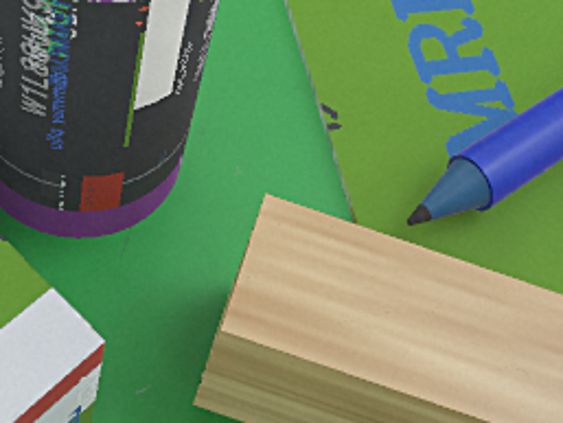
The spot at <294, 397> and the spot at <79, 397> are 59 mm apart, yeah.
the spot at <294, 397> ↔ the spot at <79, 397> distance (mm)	59
